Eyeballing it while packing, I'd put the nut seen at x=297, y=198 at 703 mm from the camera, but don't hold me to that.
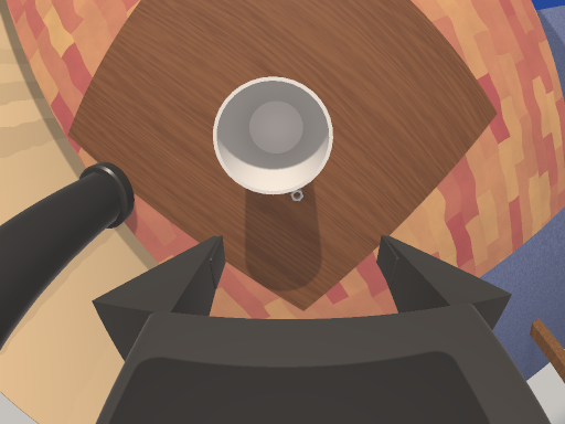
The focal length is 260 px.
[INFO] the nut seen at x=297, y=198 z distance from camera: 305 mm
